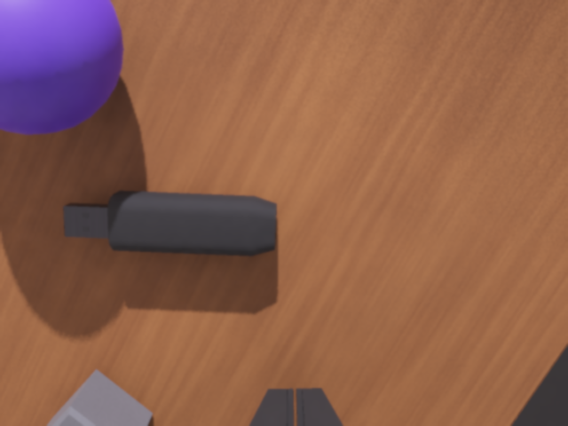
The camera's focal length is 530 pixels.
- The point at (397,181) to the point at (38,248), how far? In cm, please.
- Around 9.9 cm, point to point.
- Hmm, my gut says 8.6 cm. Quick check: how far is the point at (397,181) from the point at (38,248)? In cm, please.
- Around 9.9 cm, point to point.
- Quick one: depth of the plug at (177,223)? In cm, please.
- I'd say 13.1 cm.
